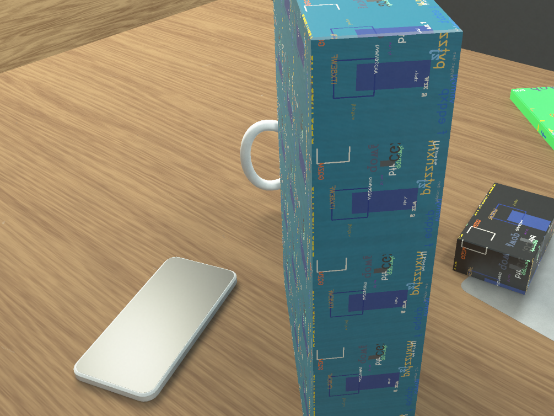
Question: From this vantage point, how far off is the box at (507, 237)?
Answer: ~0.538 meters

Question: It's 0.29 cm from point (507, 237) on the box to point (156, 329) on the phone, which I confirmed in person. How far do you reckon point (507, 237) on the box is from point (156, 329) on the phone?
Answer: It looks closer to 0.294 meters, so I'd double-check that 0.29 cm.

